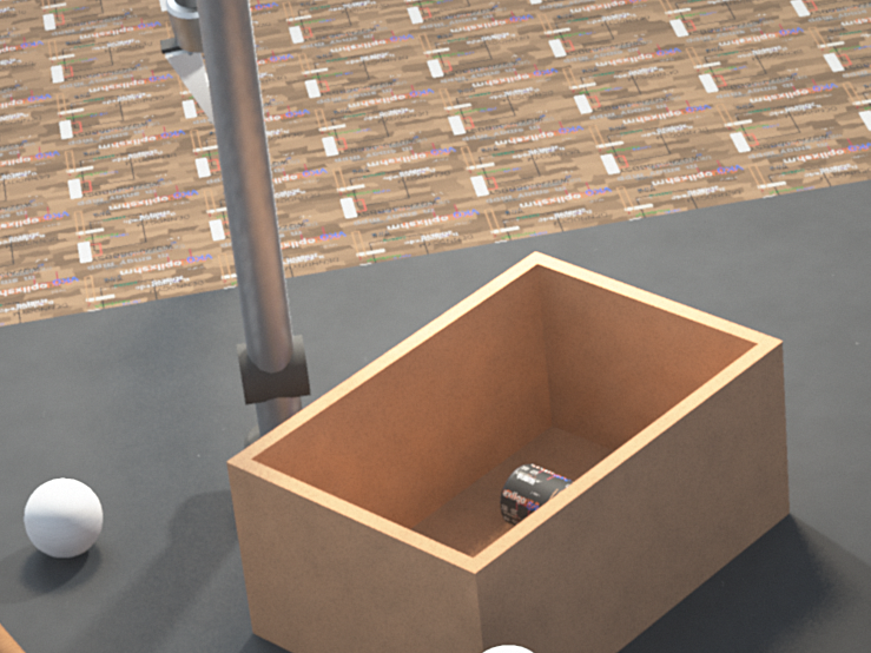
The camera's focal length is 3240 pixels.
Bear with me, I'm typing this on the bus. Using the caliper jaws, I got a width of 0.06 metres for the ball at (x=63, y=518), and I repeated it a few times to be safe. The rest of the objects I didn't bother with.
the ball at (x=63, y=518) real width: 0.06 metres
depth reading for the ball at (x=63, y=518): 2.53 metres
